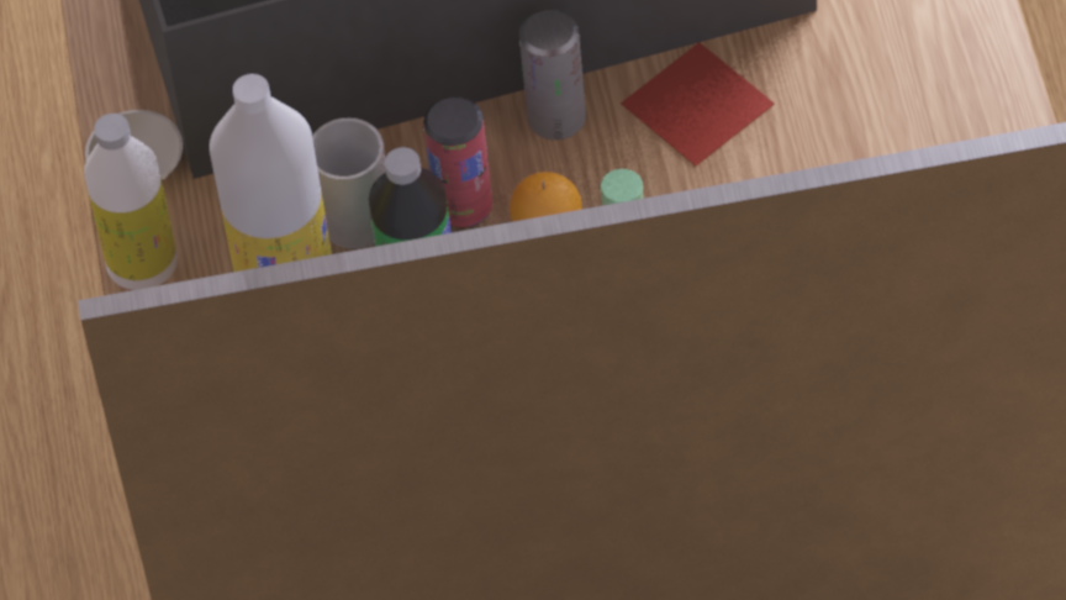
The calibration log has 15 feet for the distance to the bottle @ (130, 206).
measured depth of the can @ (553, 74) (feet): 15.3
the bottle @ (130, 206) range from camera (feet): 15
